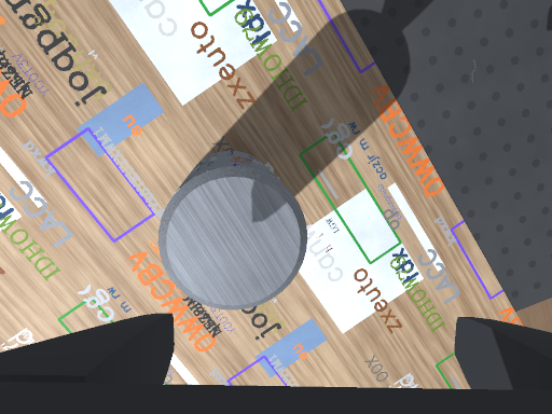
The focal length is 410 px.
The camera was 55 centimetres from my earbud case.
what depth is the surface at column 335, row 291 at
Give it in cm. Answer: 32.2 centimetres
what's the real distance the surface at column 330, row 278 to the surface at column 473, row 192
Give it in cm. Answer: 13 centimetres
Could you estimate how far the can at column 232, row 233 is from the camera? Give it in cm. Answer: 17.8 centimetres
